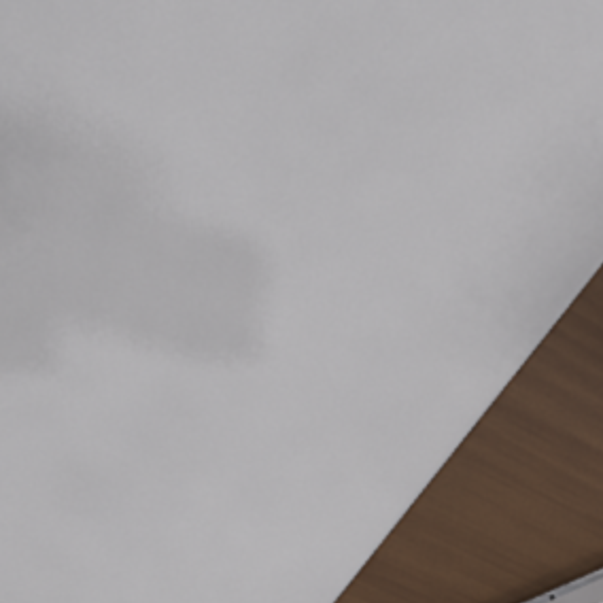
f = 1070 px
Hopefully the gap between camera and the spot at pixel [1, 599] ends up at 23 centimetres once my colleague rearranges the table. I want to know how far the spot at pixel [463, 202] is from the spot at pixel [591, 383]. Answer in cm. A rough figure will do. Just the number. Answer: 5
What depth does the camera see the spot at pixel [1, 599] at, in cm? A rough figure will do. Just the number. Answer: 22
